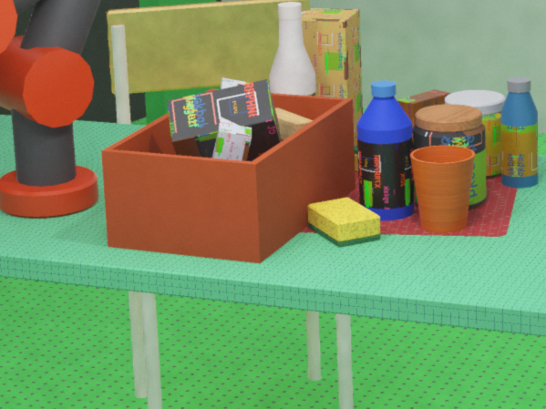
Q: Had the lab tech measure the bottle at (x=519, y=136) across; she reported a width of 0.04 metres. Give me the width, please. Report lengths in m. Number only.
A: 0.04
